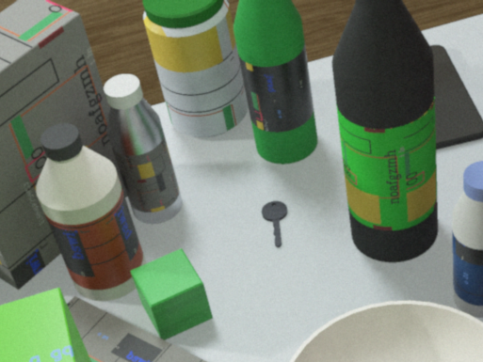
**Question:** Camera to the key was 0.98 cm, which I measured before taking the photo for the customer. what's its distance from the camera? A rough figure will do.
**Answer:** It looks closer to 0.98 m, so I'd double-check that 0.98 cm.

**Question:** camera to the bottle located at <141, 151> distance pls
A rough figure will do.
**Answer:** 0.93 m.

